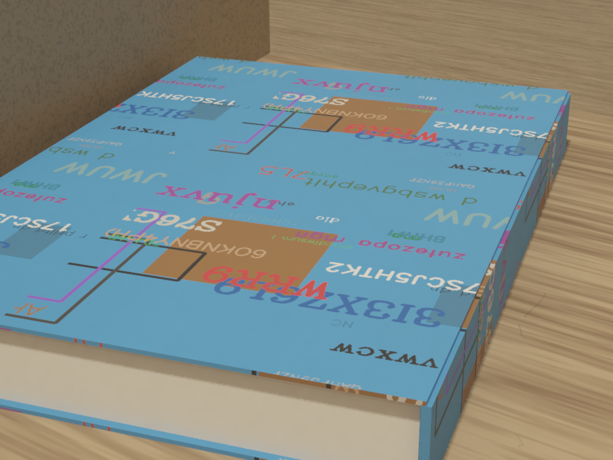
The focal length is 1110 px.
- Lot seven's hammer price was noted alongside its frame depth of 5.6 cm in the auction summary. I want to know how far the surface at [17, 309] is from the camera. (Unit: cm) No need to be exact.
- 23 cm
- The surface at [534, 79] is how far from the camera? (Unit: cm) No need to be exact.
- 259 cm
